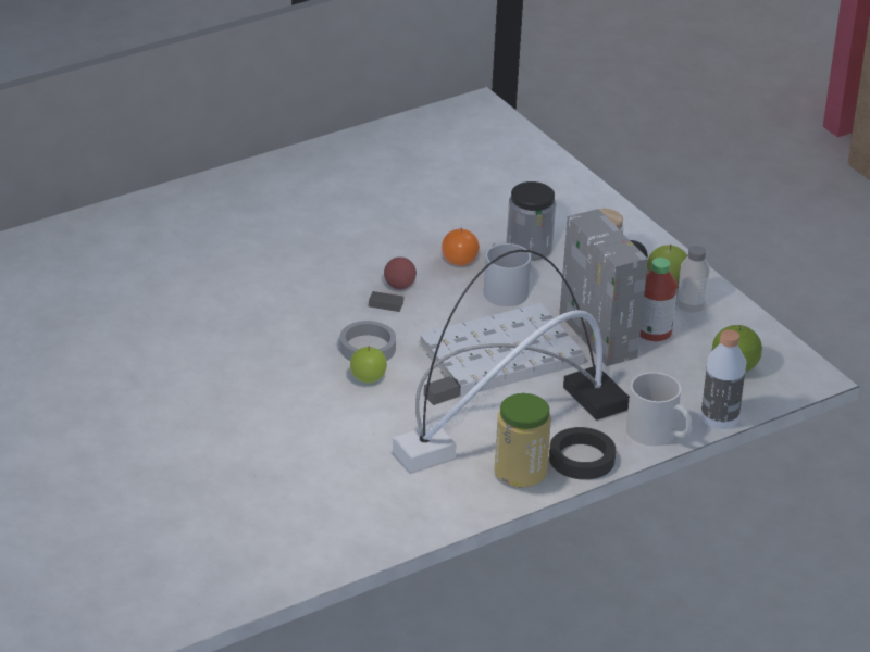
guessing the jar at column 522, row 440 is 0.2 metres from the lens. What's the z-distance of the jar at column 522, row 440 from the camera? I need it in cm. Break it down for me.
Physical span: about 8.2 cm
Endpoints: (496, 438), (548, 441)
Apparent span = sqrt((548 - 496)^2 + (441 - 438)^2) = 52 px
Focal length: about 2700 px
Depth = focal length * physical span / apparent span = 2700 * 8.2 / 52 = 425.8 cm
